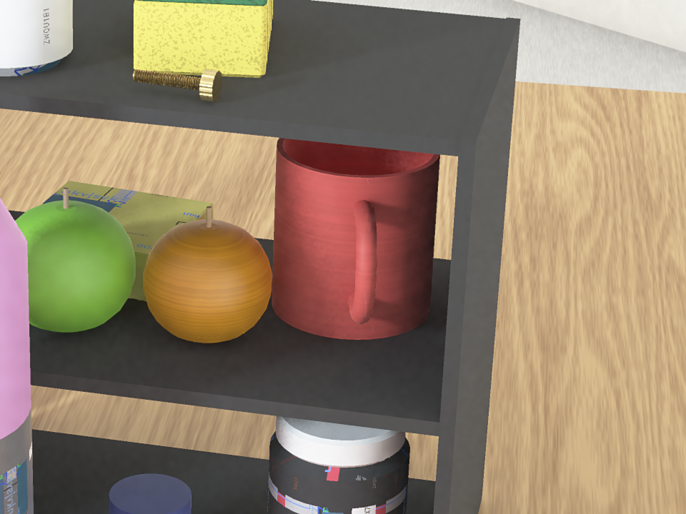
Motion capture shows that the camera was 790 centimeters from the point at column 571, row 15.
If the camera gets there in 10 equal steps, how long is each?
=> That would be 79 centimeters.
